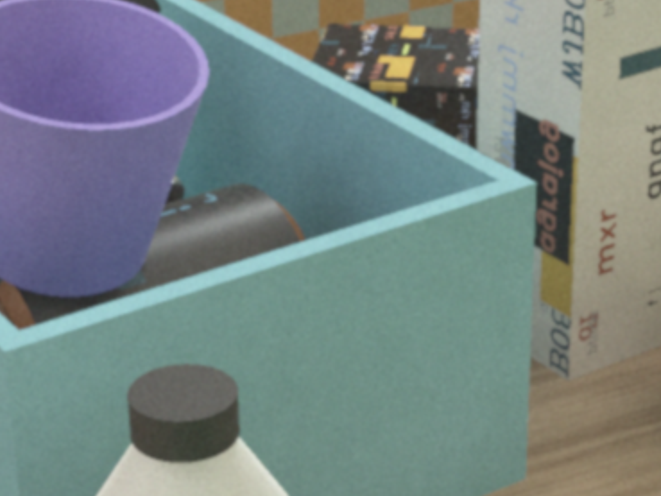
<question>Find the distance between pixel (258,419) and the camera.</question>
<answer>646 mm.</answer>
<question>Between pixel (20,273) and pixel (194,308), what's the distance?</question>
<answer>They're about 96 mm apart.</answer>
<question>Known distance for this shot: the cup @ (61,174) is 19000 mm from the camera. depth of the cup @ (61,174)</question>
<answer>I think there's been a mix-up: it looks like 646 mm, not 19000 mm.</answer>
